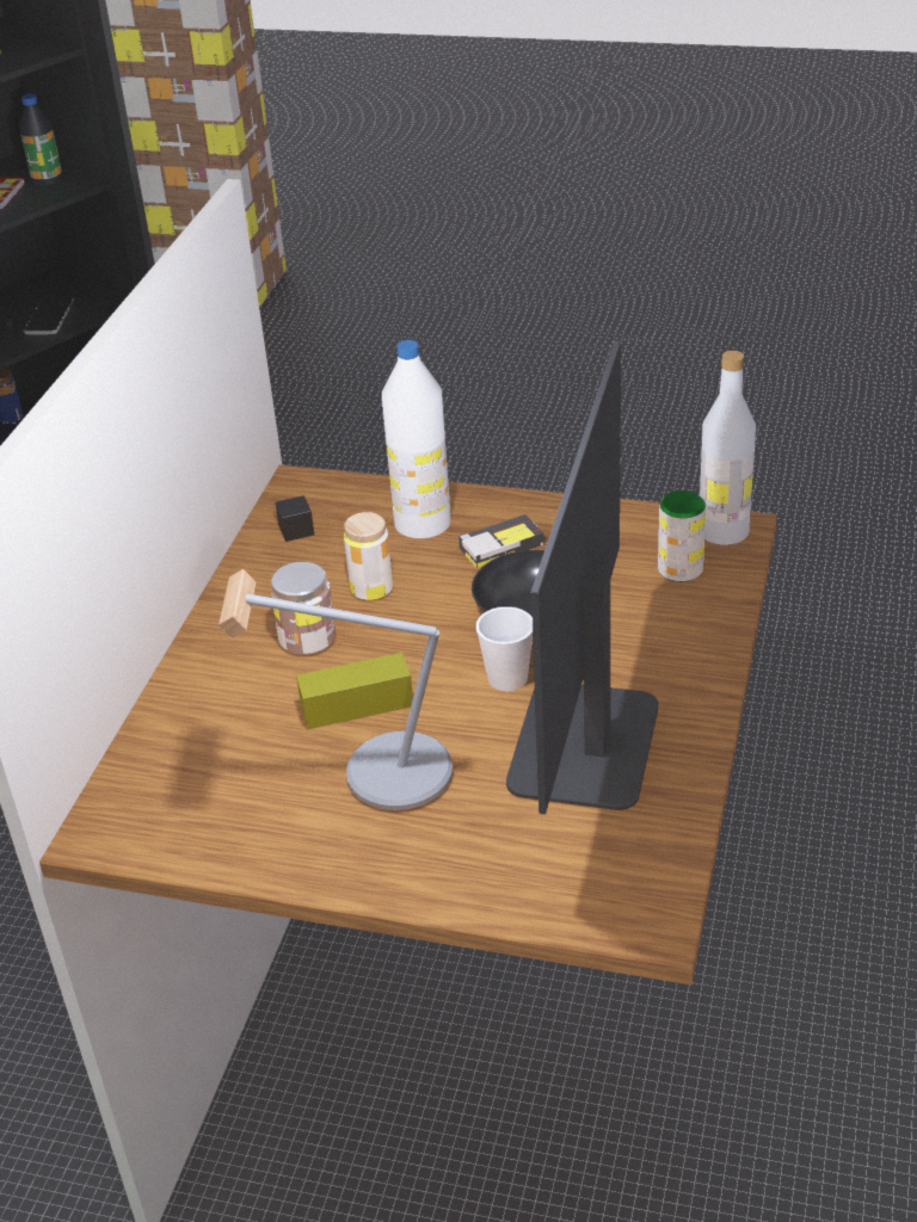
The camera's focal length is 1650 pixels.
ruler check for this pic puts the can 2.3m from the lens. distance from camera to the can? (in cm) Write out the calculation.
Depth ≈ 230.0 cm (your figure)
No estimate is needed, so the answer is 230.0 cm.
